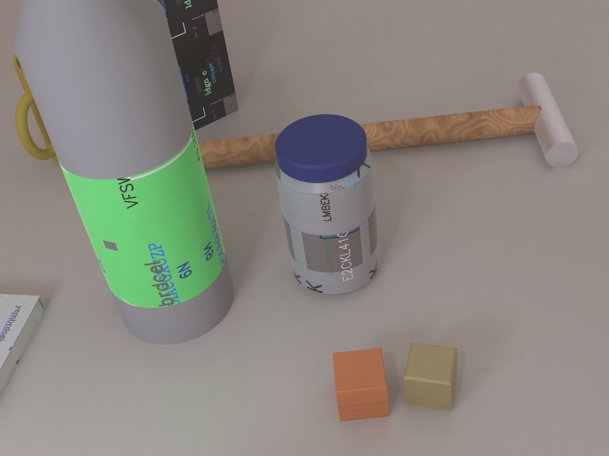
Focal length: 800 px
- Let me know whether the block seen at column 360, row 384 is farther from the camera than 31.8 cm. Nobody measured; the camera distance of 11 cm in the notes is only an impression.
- Yes.
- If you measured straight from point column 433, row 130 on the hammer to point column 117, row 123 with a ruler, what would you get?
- Taking depth into account, point column 433, row 130 on the hammer and point column 117, row 123 are 33.6 cm apart.
